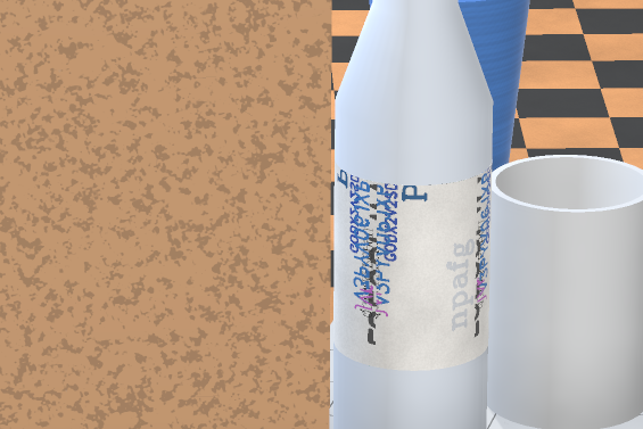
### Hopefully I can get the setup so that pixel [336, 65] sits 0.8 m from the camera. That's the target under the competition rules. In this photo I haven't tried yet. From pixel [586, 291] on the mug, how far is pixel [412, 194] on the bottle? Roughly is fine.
0.1 m

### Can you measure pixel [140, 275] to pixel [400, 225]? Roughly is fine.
0.1 m

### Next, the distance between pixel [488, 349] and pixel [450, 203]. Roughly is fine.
0.1 m

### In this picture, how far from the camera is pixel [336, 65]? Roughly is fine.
1.9 m

